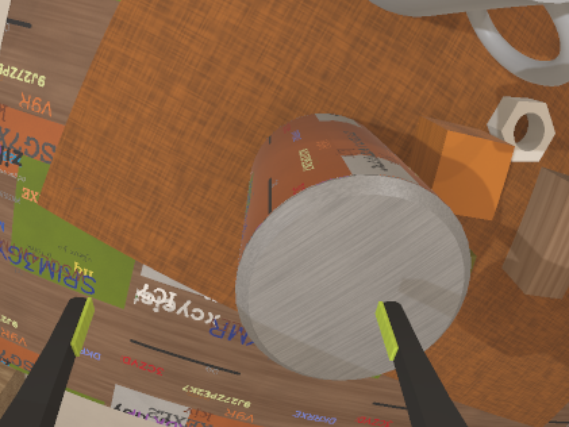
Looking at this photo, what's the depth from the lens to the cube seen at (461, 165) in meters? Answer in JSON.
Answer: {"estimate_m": 0.186}
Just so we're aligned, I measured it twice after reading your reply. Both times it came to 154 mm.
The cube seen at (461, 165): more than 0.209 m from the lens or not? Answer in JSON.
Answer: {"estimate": false}
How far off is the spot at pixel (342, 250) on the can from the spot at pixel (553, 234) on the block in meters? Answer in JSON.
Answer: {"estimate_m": 0.134}
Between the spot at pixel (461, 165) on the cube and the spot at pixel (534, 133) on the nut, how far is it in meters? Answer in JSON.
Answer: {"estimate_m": 0.057}
